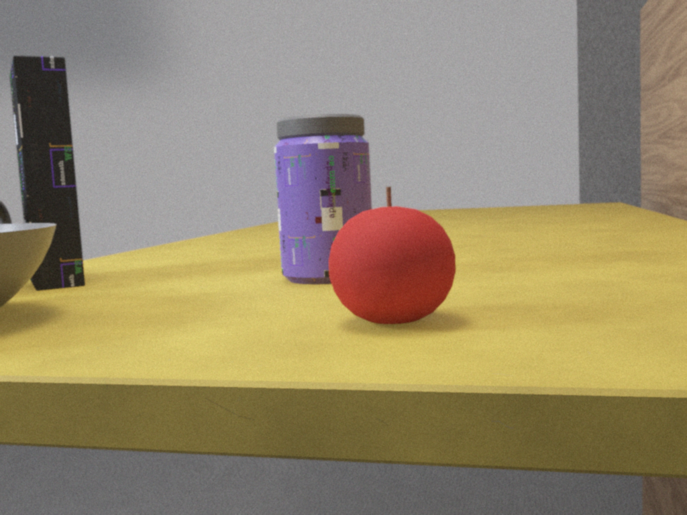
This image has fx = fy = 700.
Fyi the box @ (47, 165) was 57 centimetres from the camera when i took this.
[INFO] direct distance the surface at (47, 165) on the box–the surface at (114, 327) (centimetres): 23.1
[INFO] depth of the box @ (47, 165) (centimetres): 57
